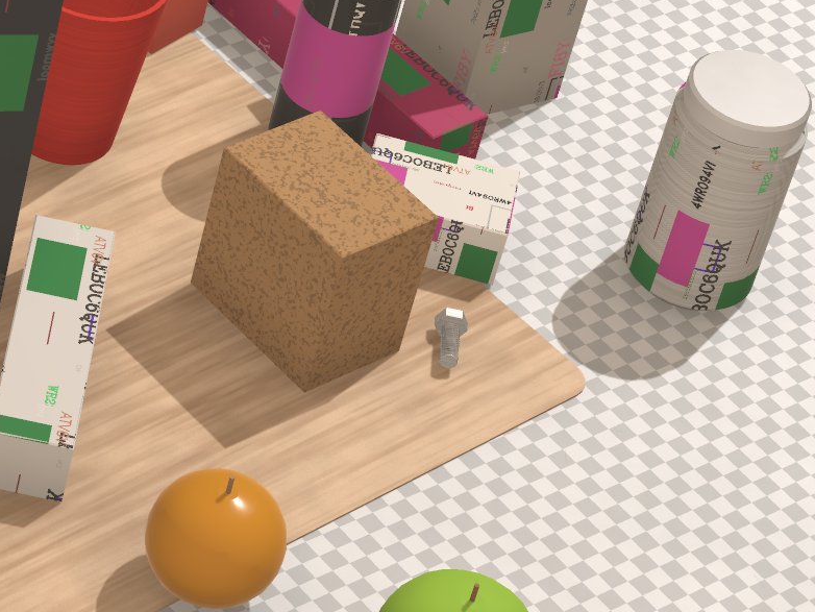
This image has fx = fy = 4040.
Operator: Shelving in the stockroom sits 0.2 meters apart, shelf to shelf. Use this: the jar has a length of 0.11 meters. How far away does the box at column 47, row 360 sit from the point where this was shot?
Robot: 1.54 meters
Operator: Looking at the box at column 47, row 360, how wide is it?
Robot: 0.03 meters
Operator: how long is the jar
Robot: 0.11 meters
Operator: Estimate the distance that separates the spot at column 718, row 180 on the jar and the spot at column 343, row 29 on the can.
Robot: 0.16 meters
